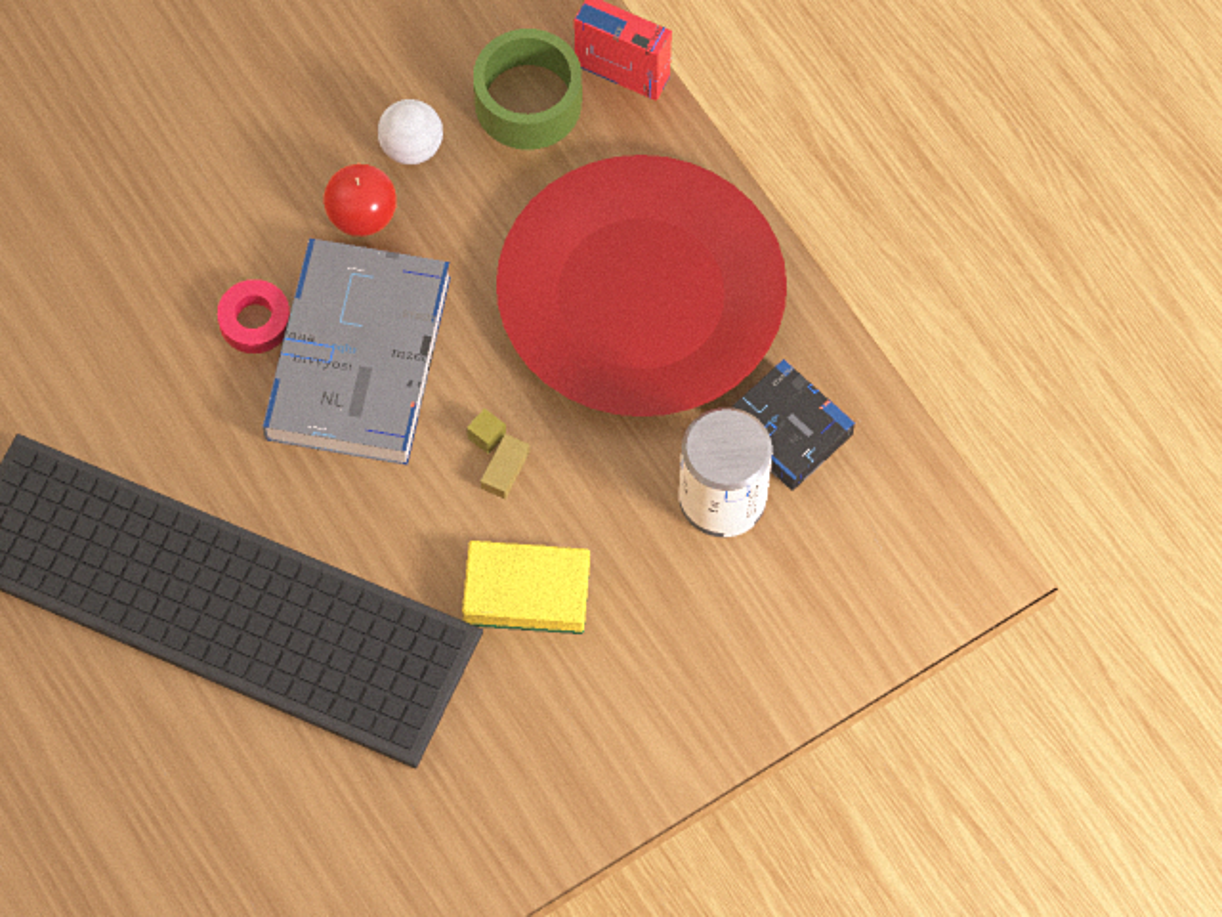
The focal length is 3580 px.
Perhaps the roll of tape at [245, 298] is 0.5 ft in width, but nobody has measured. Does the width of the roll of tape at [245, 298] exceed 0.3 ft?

no

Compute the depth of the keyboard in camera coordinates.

9.7 ft

